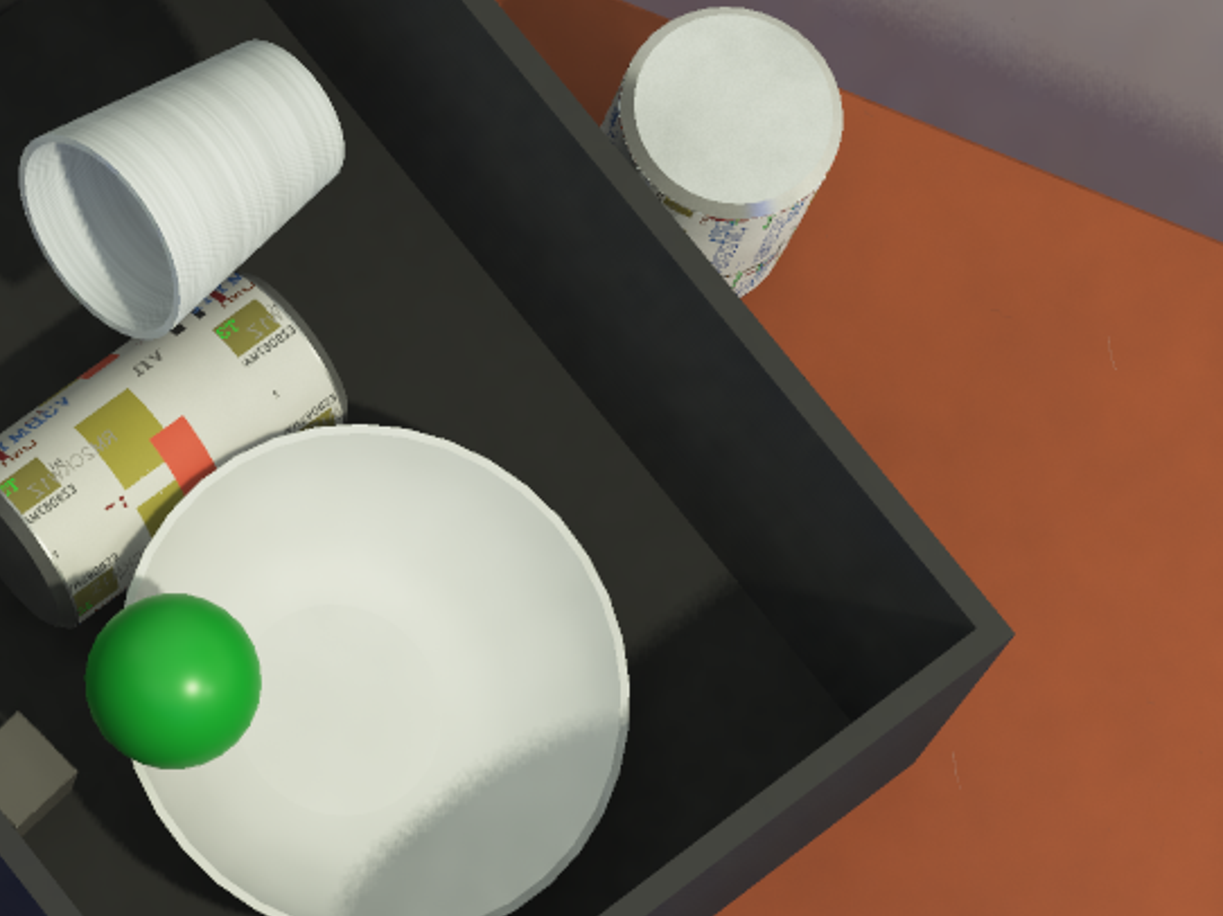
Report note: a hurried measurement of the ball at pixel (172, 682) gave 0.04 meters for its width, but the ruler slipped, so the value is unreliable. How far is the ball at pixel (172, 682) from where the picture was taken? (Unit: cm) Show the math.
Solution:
Real size ≈ 5.5 cm
Edges: (86, 681), (260, 681)
Apparent size = 260 - 86 = 174 px
Focal length ≈ 7490 px
Distance from the camera = focal length · real size / apparent size = 7490 · 5.5 / 174 = 236.8 cm
